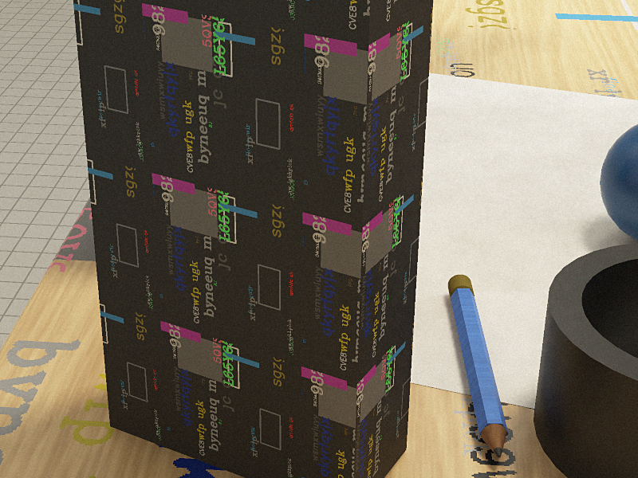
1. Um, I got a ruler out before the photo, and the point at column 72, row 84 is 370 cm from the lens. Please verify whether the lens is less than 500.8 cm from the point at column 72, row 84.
yes
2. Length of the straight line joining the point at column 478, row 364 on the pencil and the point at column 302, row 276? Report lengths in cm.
approx. 14 cm
